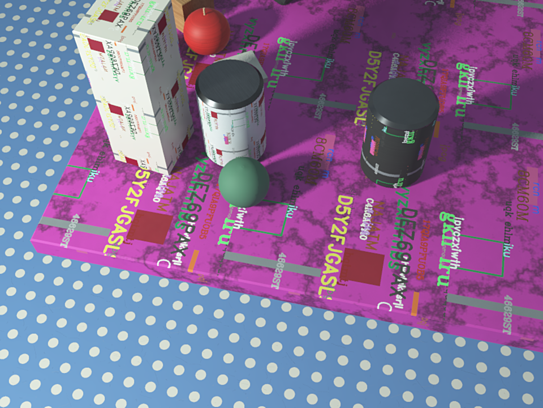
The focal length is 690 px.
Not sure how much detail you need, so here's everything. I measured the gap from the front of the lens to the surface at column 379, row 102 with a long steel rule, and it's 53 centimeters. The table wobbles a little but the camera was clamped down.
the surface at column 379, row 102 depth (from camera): 53 centimeters
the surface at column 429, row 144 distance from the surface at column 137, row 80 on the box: 23.2 centimeters
